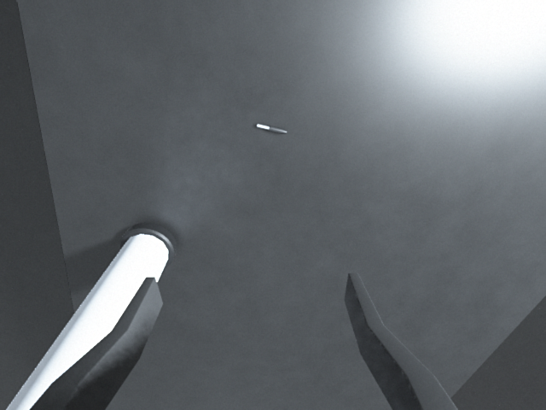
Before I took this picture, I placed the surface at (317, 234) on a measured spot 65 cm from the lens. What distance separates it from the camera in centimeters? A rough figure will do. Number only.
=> 65
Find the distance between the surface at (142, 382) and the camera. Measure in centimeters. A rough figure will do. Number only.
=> 91
